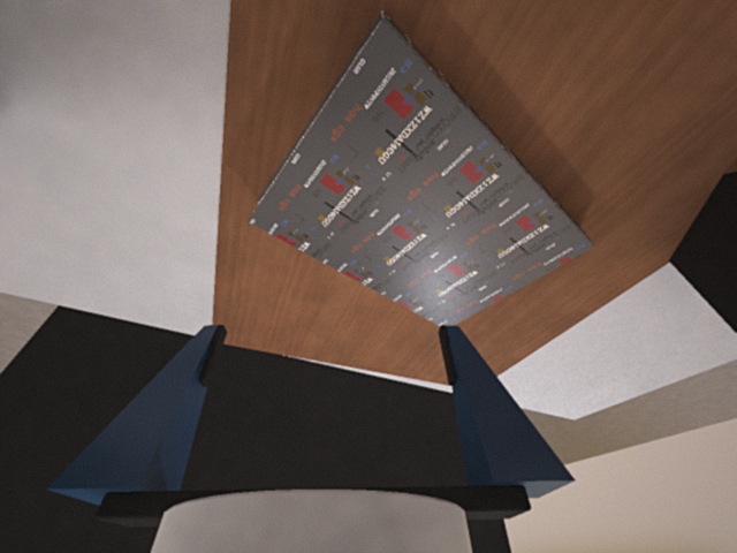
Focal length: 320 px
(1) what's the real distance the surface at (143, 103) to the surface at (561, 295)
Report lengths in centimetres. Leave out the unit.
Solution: 37.6
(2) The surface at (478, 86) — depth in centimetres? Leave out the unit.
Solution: 18.4
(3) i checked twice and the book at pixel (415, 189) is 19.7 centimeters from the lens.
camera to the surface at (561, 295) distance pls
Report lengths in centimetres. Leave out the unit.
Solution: 30.9
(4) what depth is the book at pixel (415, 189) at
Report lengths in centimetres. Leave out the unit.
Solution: 19.7
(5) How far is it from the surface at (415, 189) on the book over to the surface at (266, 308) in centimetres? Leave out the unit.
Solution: 20.4
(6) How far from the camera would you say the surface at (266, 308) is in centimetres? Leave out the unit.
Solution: 32.5
